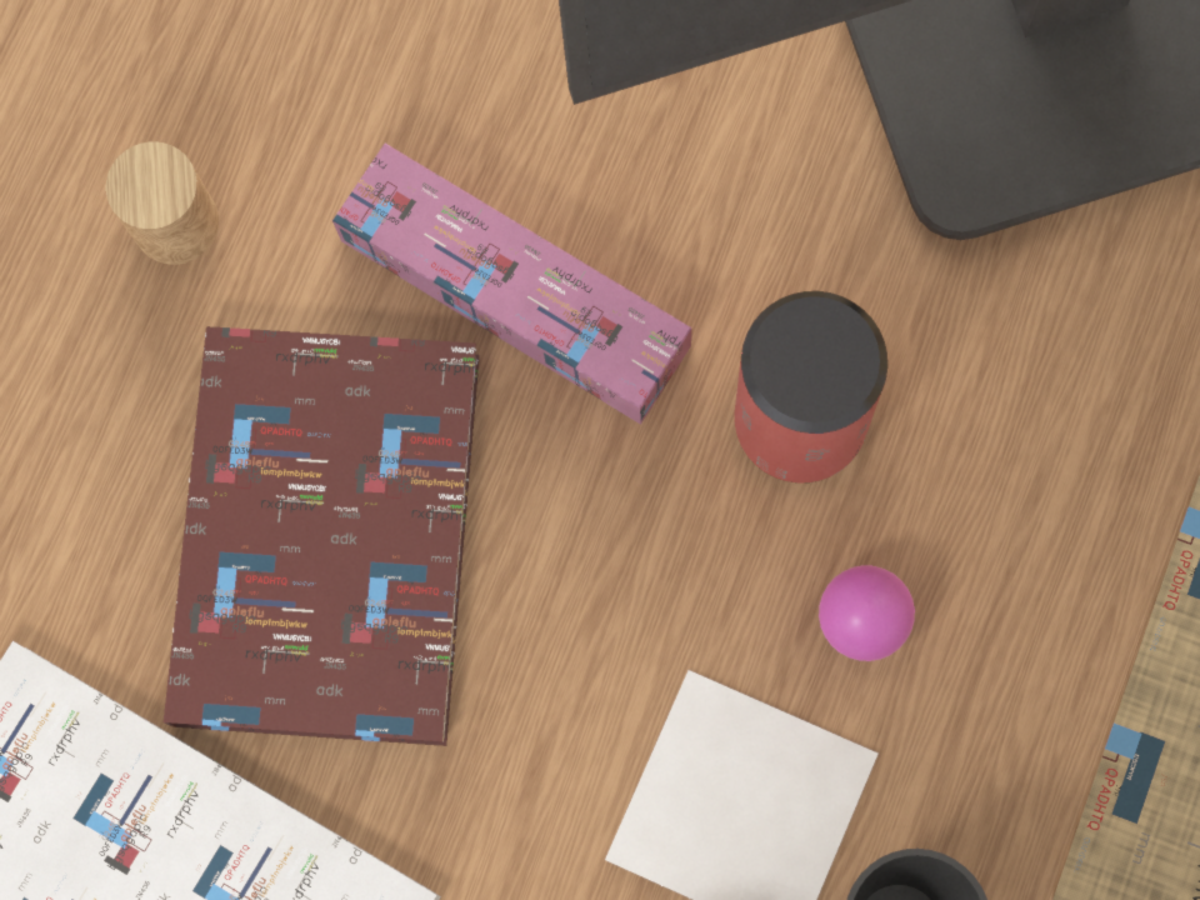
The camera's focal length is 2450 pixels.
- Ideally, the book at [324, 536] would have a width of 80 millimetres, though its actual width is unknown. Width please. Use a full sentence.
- The book at [324, 536] has a width of 136 millimetres.
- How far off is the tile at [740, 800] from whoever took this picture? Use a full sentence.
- The z-distance from the camera to the tile at [740, 800] is 1176 millimetres.
